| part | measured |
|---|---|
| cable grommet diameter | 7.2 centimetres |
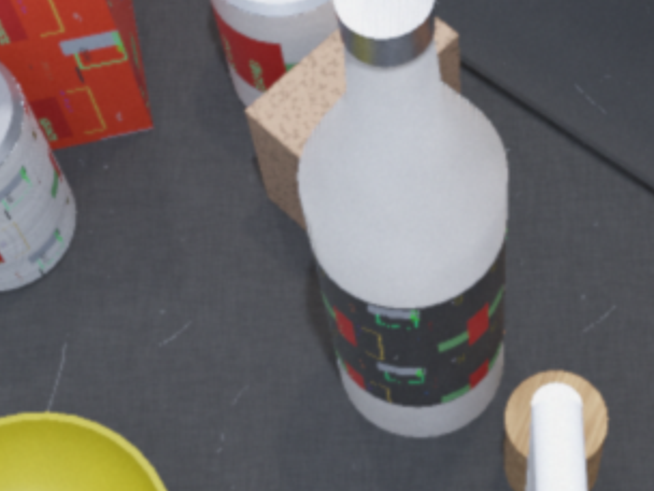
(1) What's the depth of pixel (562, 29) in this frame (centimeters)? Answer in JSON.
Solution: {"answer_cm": 83.1}
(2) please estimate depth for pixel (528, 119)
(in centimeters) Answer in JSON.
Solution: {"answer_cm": 82.2}
